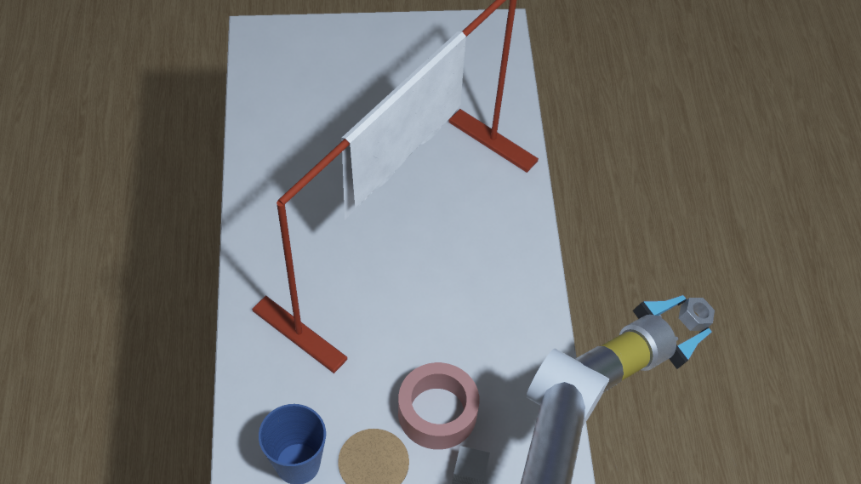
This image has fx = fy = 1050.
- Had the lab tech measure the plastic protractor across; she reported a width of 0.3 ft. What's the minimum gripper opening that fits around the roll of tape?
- That'd be about 0.4 ft.
